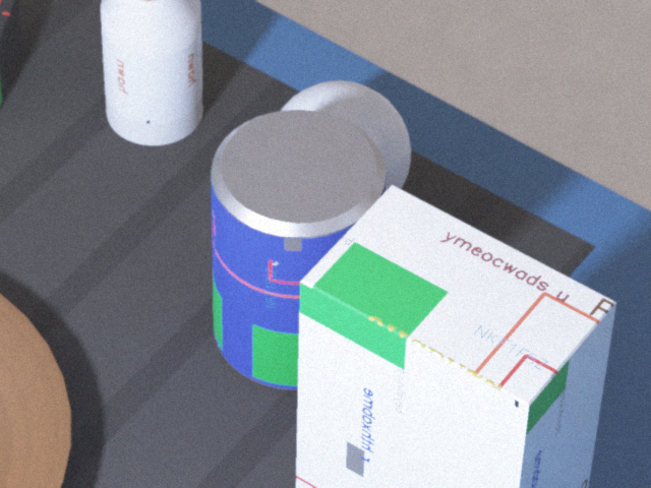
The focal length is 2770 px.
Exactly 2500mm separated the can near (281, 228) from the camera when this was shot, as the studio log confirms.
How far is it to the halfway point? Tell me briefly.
It works out to 1250mm.
